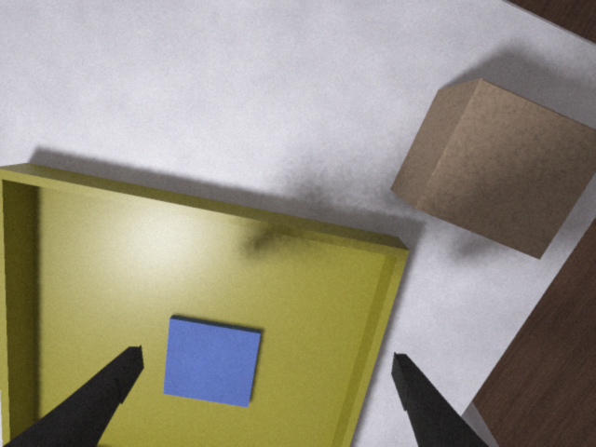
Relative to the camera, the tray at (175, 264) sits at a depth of 22.1cm.
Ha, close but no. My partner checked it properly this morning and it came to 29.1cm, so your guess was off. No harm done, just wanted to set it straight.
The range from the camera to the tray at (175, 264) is 29.1cm.
